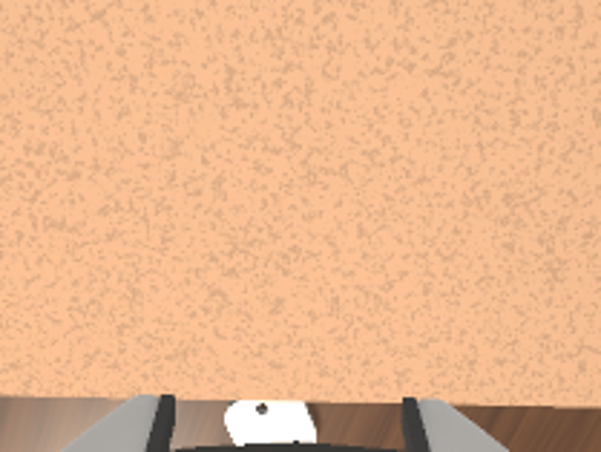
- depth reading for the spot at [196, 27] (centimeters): 18.2
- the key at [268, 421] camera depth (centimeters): 23.8
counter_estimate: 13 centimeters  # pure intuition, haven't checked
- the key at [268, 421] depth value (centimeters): 23.8
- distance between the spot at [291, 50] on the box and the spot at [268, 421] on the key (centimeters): 11.3
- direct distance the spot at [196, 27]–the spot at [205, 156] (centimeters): 3
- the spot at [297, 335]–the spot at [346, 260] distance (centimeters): 2.5
